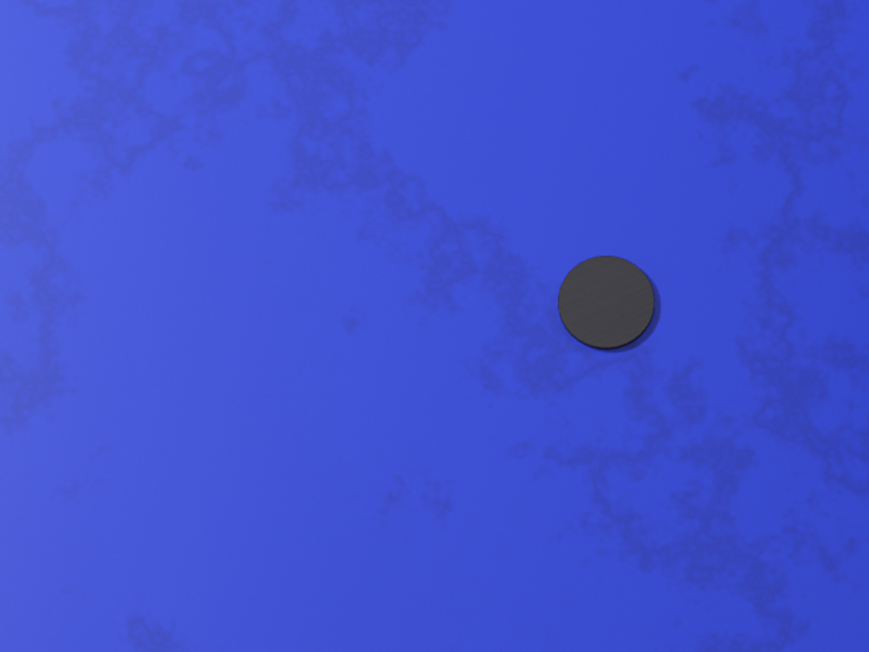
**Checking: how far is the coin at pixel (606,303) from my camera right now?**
103.2 cm or so.

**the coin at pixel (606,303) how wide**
roughly 2.5 cm

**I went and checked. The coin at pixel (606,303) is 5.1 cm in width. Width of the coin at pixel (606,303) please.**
5.1 cm

